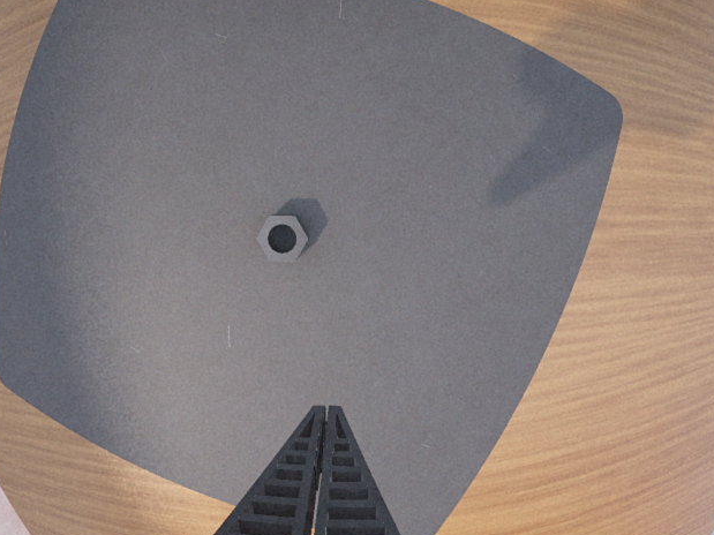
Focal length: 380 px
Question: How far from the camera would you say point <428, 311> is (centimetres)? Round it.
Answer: 23 cm

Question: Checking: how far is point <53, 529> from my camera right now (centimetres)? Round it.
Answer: 28 cm

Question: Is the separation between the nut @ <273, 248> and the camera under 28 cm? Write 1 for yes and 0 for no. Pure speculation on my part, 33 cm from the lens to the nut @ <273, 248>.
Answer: 1

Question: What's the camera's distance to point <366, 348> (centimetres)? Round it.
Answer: 23 cm

